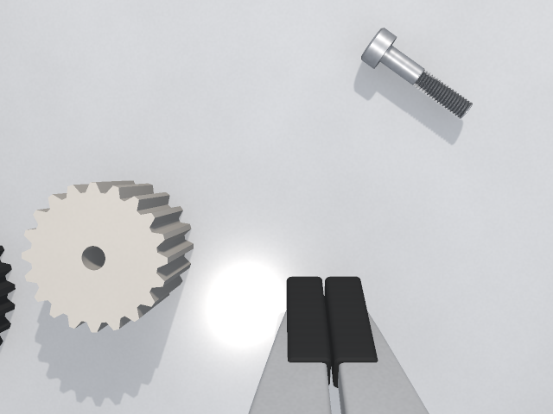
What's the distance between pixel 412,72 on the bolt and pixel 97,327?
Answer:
9.9 centimeters.
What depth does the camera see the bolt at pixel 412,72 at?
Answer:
12.8 centimeters.
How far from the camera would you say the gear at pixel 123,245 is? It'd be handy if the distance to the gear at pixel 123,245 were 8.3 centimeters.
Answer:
12.1 centimeters.
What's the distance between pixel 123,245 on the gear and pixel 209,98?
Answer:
4.7 centimeters.
